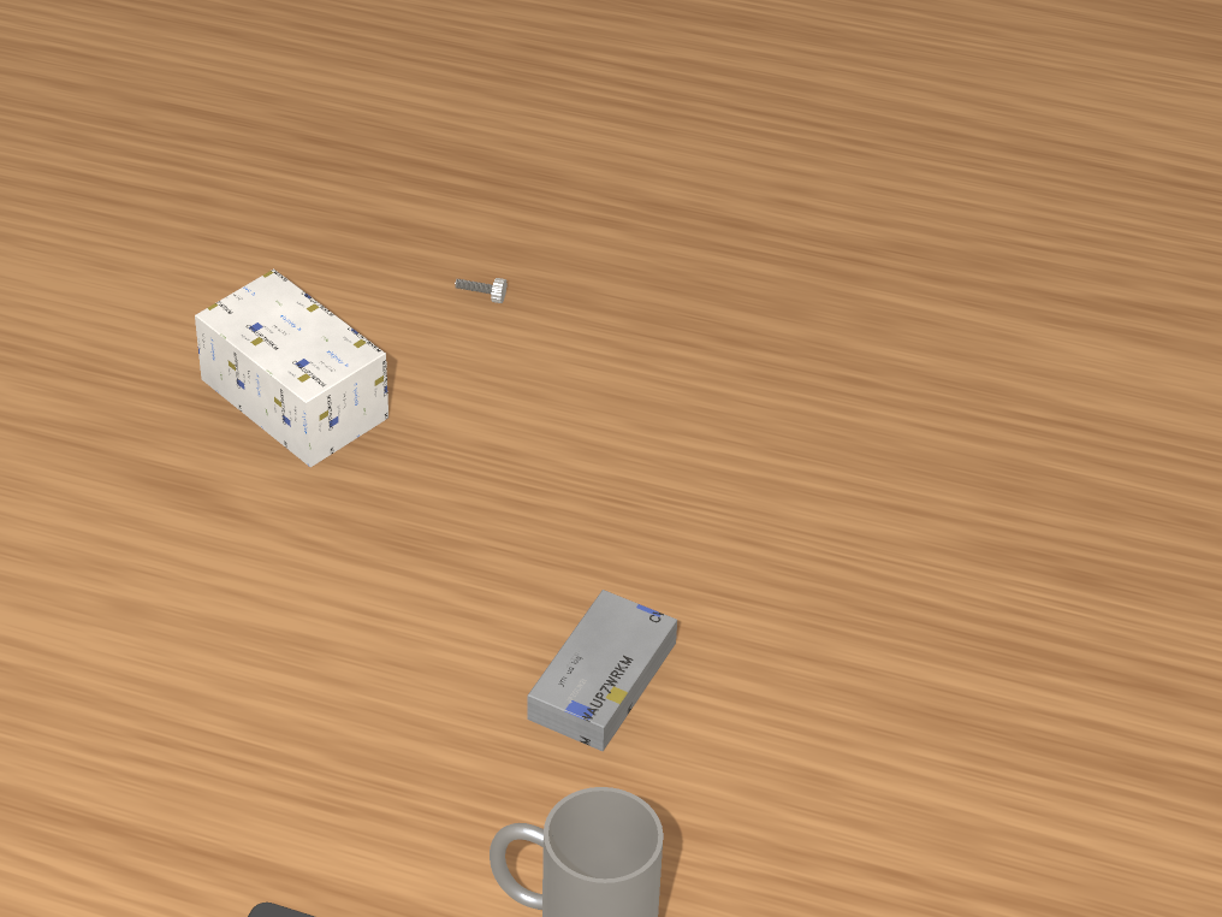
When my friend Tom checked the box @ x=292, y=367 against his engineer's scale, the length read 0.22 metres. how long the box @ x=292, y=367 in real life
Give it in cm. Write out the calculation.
Actual span ≈ 22.0 cm (from the question)
No estimate is needed, so the answer is 22.0 cm.
